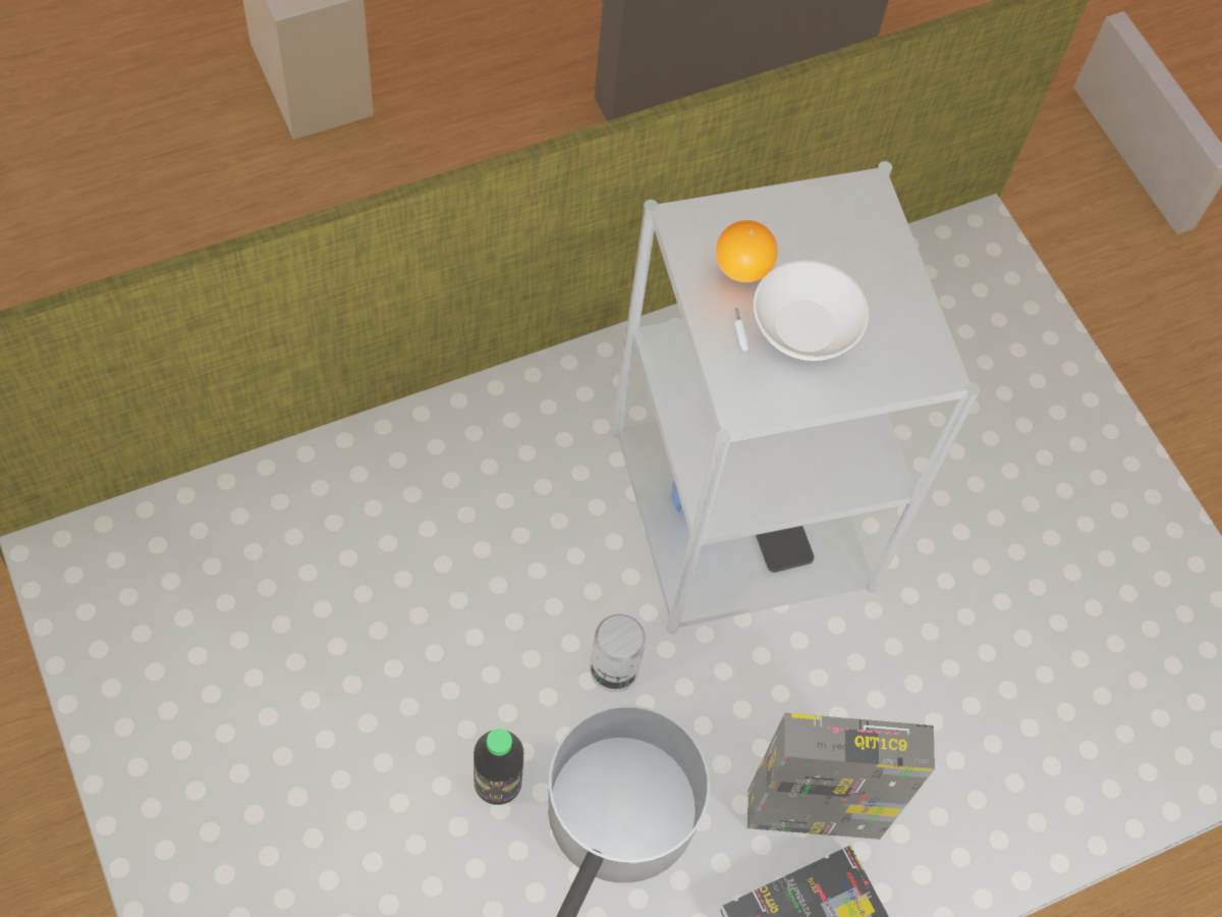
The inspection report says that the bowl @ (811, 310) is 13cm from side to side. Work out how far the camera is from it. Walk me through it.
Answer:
Actual size = 13.0 cm, as given
Edge pixels: (754, 310), (868, 310)
Size in the image = 868 − 754 = 114 px
Focal length ≈ 1700 px
Depth = focal length × actual size / size in the image = 1700 × 13.0 / 114 = 193.9 cm
